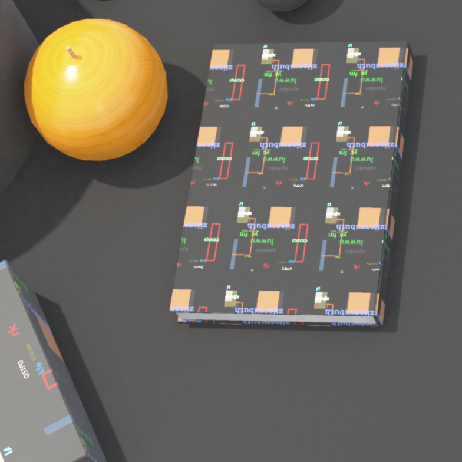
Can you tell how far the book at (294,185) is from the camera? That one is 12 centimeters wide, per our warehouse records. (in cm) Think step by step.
True size: about 12.0 cm (as stated)
Edge pixels: (193, 170), (397, 194)
Size in the image = sqrt((397 - 193)^2 + (194 - 170)^2) = 205 px
Focal length: about 2010 px
Distance = focal length * true size / size in the image = 2010 * 12.0 / 205 = 117.7 cm
